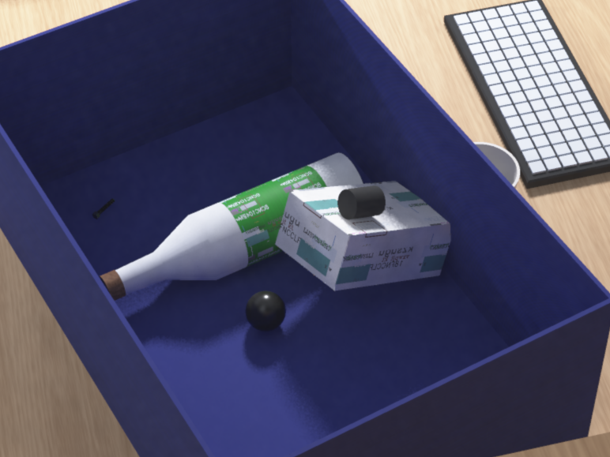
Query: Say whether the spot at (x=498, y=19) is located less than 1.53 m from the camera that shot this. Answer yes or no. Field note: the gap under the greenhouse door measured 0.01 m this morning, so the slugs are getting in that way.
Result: no
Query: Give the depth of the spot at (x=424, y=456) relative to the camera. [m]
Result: 1.53
